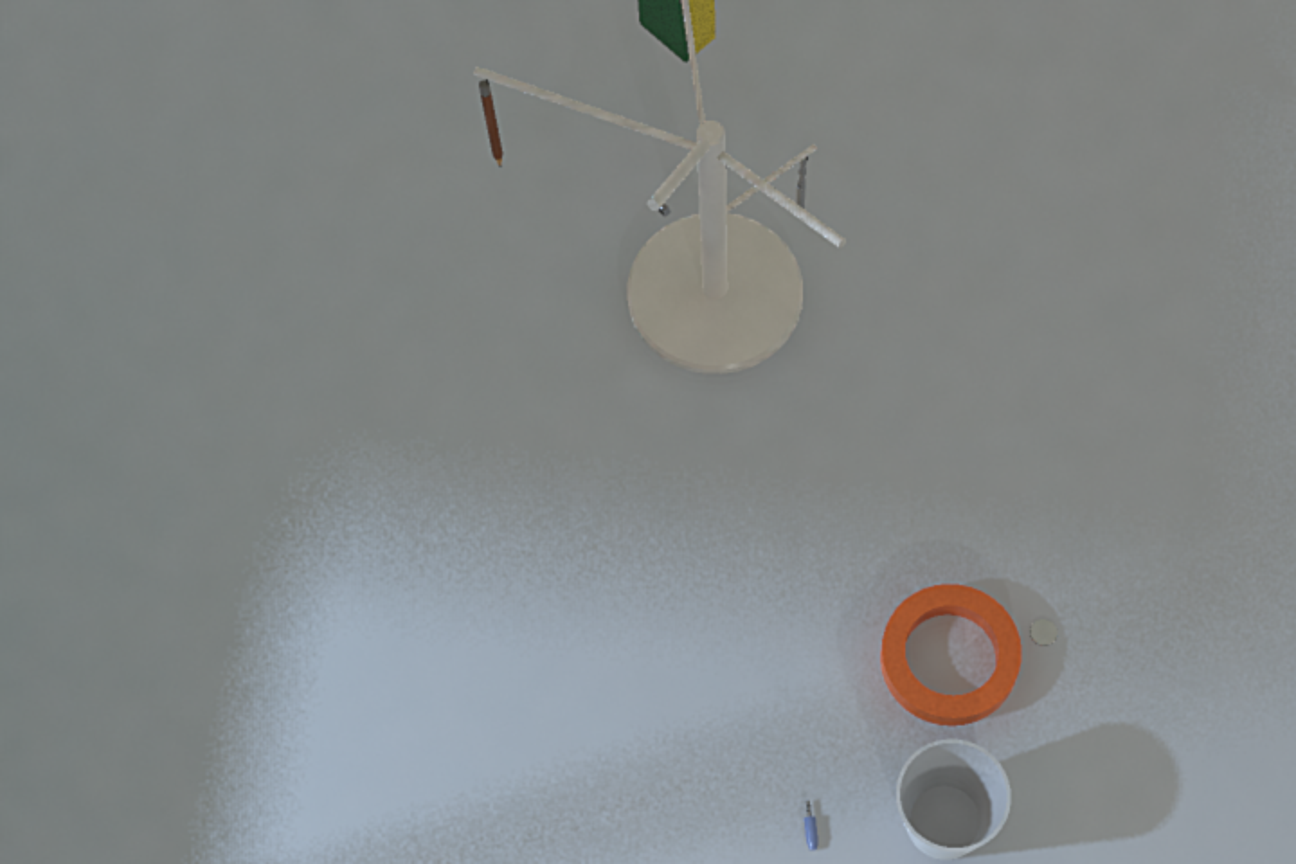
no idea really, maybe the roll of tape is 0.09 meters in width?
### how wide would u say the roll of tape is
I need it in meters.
0.11

